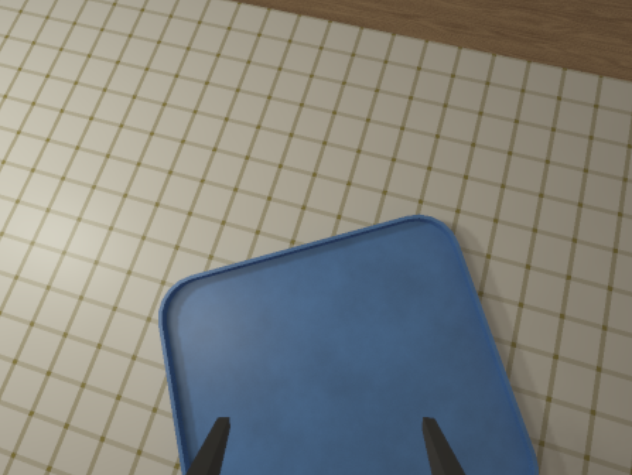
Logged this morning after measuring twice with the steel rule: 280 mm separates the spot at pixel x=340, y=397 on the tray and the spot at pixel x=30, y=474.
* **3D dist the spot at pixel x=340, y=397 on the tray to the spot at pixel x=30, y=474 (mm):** 280
